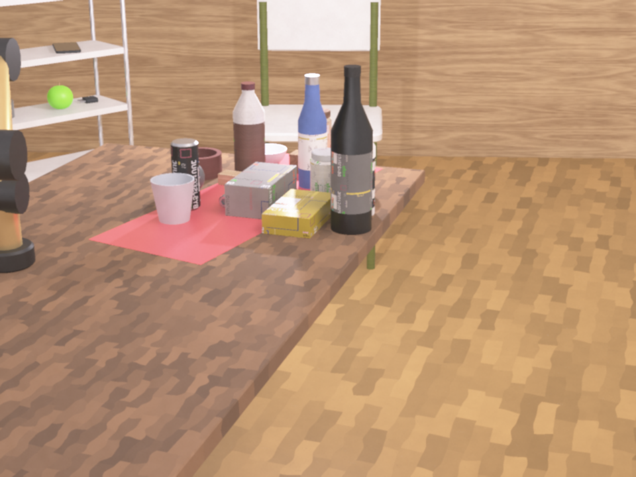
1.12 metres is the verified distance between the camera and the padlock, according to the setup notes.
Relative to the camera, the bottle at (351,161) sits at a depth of 1.87 metres.
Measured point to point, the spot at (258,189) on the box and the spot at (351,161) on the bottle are 0.21 metres apart.
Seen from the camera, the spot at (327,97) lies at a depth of 4.73 metres.
